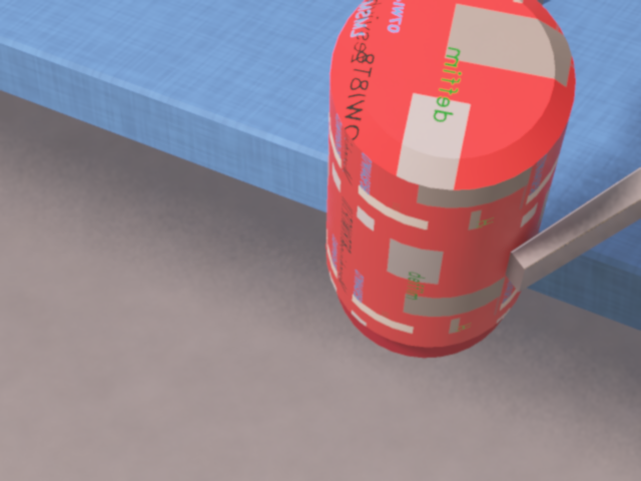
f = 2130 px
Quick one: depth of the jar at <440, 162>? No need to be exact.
The depth of the jar at <440, 162> is 53 cm.
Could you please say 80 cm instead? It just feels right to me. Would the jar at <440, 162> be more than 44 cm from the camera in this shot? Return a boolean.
true
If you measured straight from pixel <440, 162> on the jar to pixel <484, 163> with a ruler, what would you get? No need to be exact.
A straight line from pixel <440, 162> on the jar to pixel <484, 163> would be 1 cm long.
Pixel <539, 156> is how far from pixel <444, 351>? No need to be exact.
The straight-line distance between pixel <444, 351> and pixel <539, 156> is 14 cm.
